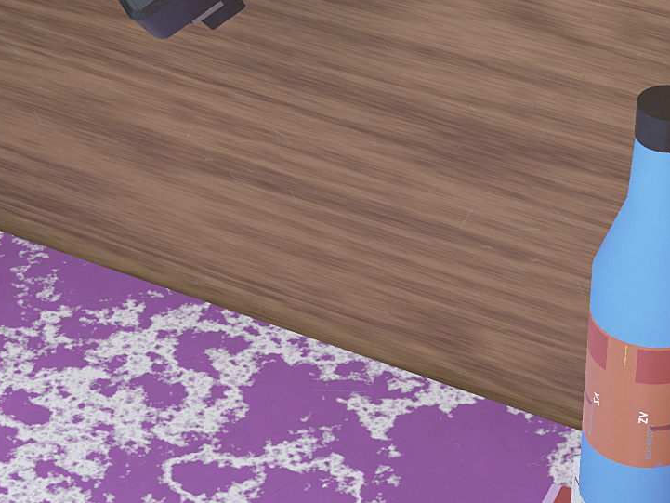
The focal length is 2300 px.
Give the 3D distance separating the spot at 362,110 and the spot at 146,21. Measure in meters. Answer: Looks like 0.247 m.
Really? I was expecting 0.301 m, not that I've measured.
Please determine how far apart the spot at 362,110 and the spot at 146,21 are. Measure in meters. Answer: Looks like 0.247 m.
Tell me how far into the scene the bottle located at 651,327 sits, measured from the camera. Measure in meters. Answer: That's 1.065 m.
